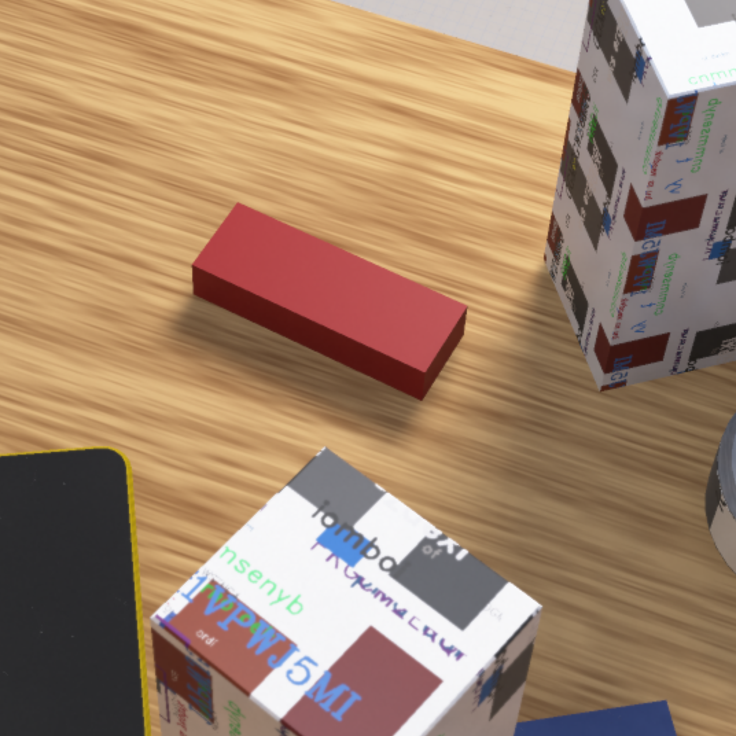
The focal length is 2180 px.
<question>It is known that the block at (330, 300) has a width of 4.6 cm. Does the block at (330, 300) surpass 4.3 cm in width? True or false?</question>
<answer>True.</answer>
